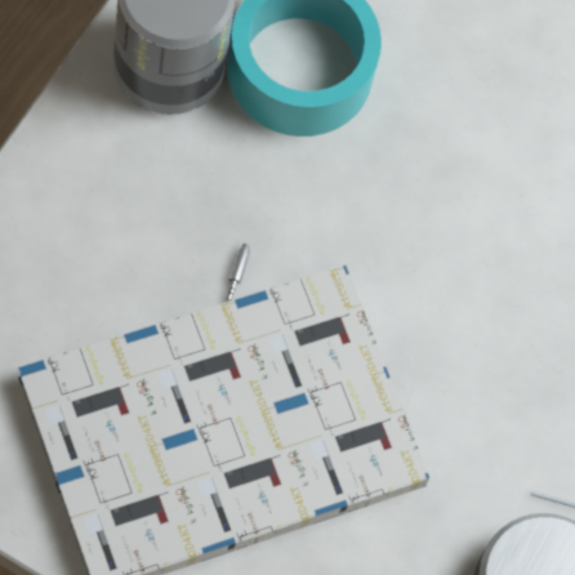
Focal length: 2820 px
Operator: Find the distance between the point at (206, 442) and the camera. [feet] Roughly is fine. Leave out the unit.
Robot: 6
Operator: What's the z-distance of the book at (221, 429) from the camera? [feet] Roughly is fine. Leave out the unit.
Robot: 6
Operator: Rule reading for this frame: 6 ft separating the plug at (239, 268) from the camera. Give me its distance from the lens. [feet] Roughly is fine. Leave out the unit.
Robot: 6
